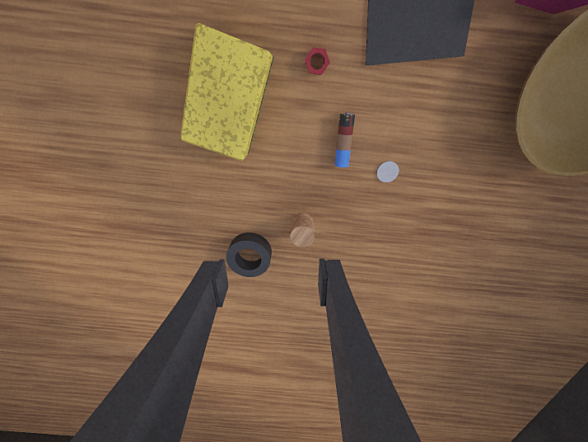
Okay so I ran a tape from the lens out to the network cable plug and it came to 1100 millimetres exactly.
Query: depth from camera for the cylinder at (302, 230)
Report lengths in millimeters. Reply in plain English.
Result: Somewhere near 280 millimetres.
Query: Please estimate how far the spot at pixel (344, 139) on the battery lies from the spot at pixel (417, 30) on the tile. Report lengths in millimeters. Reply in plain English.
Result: Estimated: 105 millimetres.
